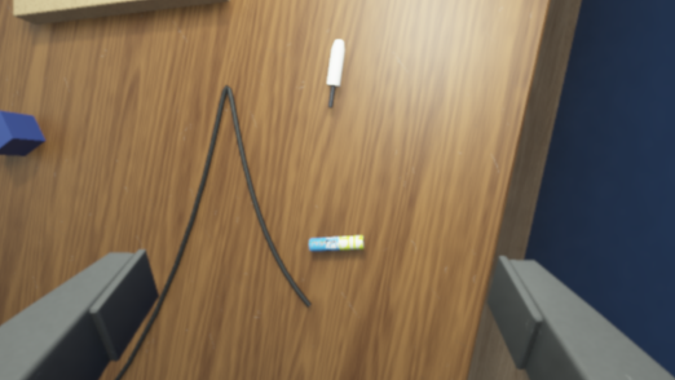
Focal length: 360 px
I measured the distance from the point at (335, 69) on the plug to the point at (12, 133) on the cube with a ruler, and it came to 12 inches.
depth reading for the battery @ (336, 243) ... 11.4 inches
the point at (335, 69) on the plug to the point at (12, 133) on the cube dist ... 12 inches
